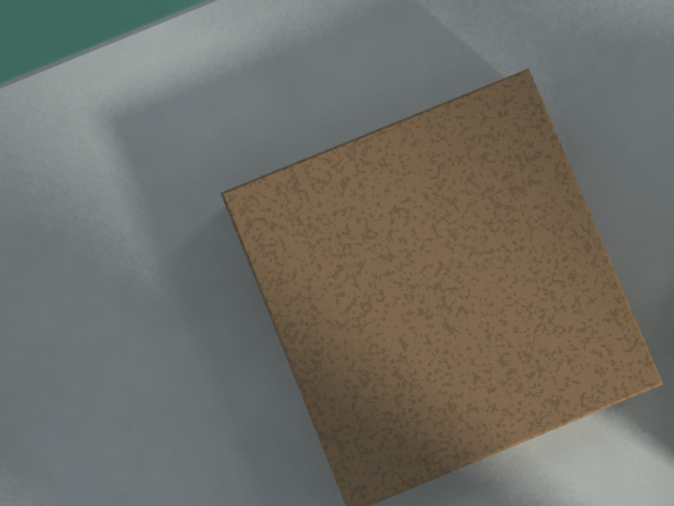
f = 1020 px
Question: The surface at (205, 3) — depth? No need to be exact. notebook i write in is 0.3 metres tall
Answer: Roughly 0.3 metres.

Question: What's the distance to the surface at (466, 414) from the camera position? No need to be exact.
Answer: I'd say 0.27 metres.

